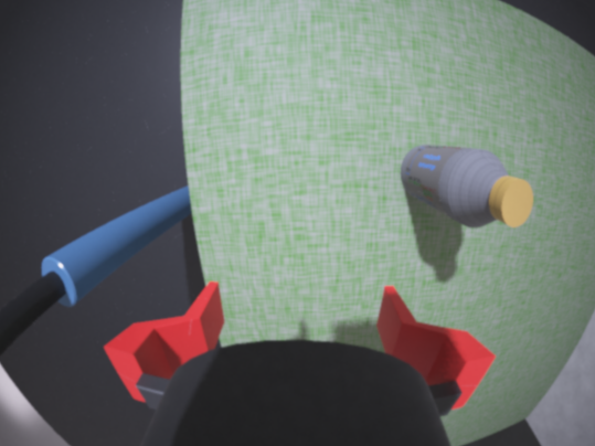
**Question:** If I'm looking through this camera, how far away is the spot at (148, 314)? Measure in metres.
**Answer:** 1.042 meters

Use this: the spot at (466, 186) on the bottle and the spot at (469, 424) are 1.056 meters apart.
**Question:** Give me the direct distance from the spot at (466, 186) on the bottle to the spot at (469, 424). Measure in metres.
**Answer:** 1.056 meters

